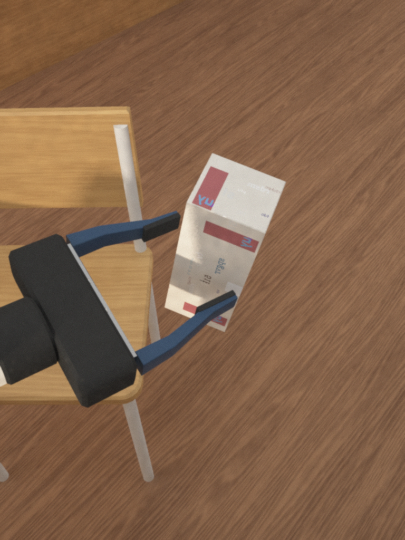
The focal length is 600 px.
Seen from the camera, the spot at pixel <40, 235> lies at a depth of 212 cm.
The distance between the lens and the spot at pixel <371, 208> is 215 cm.
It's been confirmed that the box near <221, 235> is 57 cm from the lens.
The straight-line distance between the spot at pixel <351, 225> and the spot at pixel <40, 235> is 117 cm.
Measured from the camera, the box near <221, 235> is 57 cm away.
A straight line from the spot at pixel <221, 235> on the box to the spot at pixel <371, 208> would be 185 cm long.
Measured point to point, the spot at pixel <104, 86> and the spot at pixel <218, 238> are 251 cm apart.
